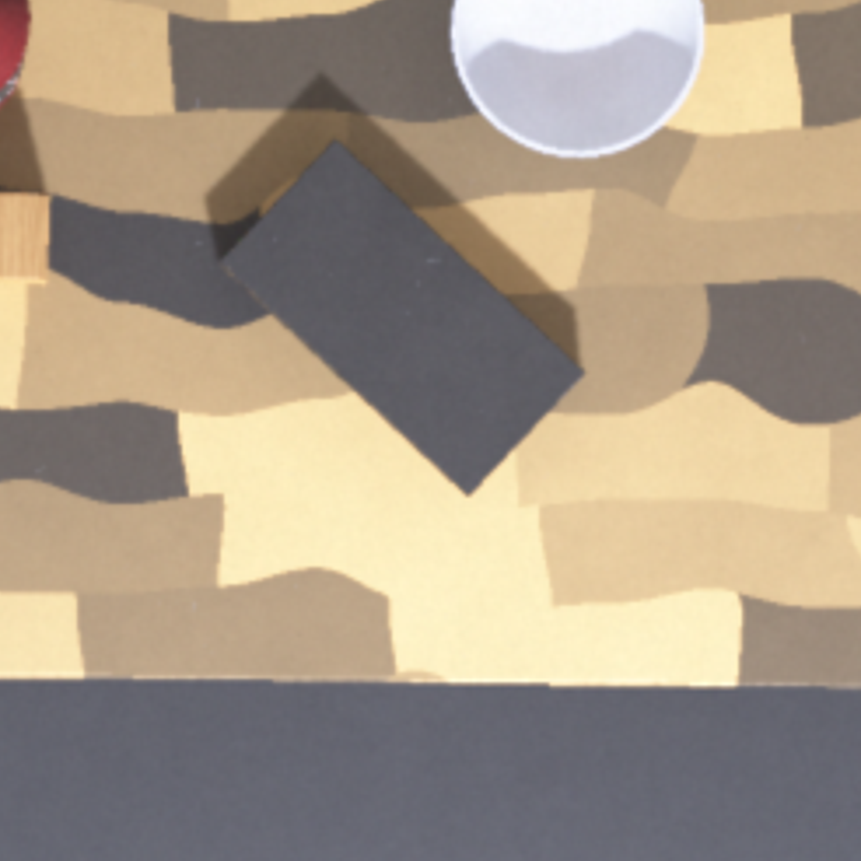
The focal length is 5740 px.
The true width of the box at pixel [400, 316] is 0.1 m.
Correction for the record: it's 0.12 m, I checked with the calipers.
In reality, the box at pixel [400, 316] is 0.12 m wide.
